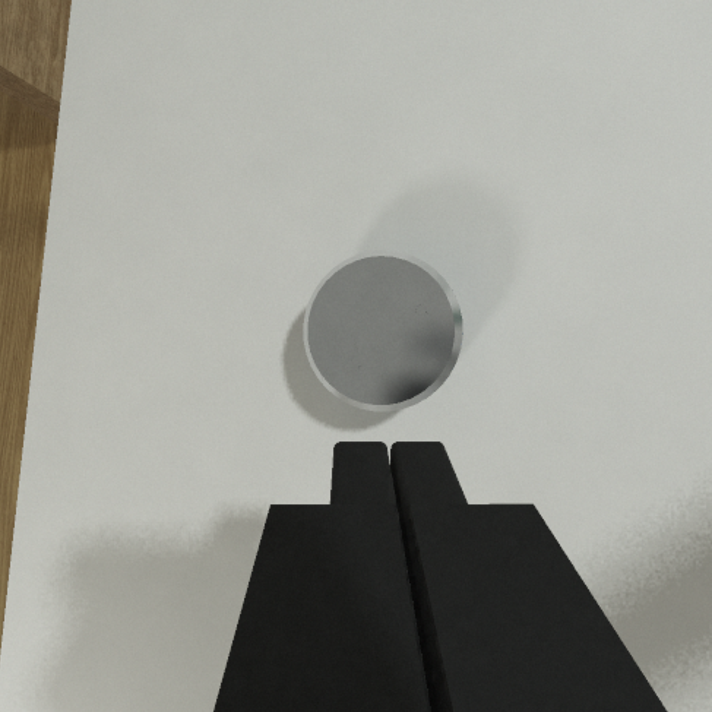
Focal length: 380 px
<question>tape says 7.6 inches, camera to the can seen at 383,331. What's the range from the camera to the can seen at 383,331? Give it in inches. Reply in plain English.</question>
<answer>That's 7.6 inches.</answer>
